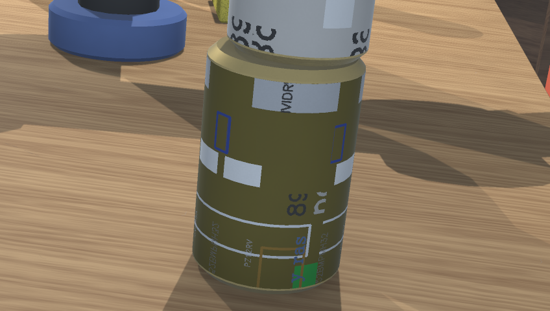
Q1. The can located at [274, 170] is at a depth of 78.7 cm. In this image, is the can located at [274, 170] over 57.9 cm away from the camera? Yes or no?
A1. yes

